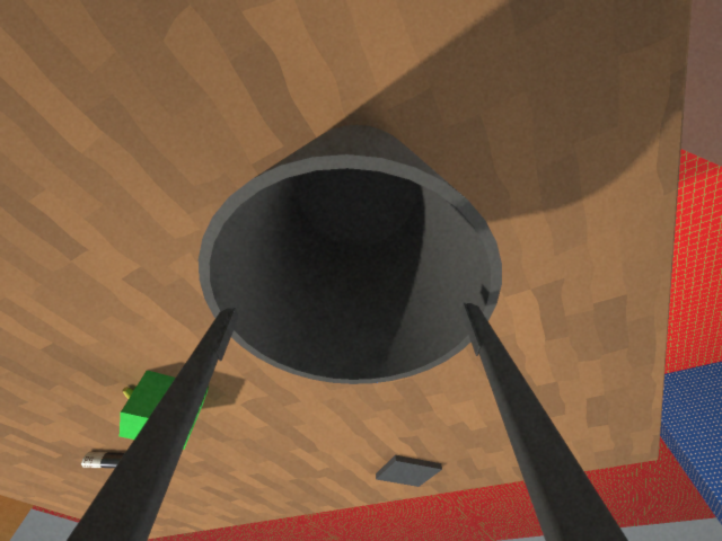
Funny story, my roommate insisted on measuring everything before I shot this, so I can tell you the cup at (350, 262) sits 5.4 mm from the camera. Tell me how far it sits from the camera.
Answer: That 5.4 mm doesn't fit this picture. I'd estimate 163 mm.
